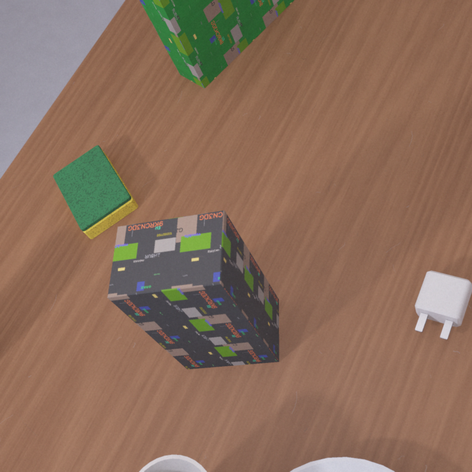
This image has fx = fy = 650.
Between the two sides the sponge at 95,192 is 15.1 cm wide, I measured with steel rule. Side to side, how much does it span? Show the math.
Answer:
Real span ≈ 15.1 cm (from the question)
Answer: 15.1 cm
